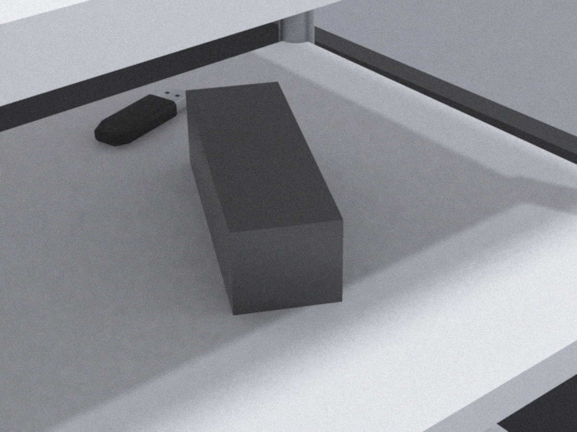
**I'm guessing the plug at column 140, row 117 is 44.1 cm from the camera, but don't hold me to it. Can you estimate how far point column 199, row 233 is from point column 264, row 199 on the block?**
About 4.8 cm apart.

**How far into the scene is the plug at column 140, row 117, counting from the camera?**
That's 46.7 cm.

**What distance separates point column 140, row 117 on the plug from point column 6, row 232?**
roughly 8.3 cm

